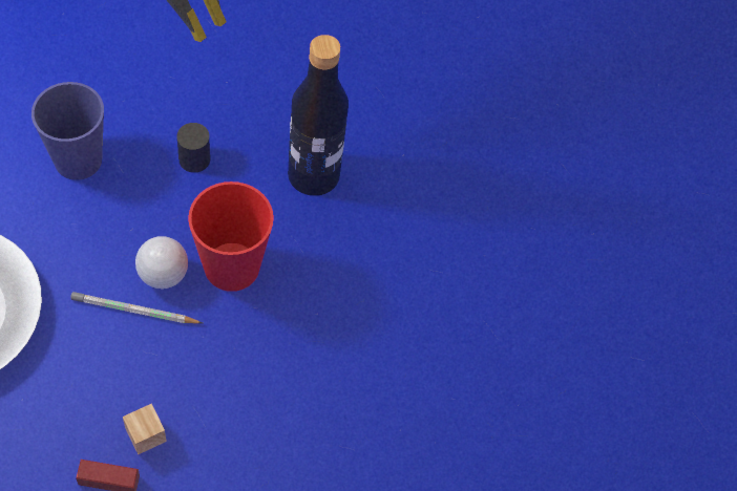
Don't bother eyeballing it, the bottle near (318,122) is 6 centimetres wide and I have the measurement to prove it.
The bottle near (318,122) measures 6 centimetres across.
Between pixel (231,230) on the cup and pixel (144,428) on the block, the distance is 26 centimetres.
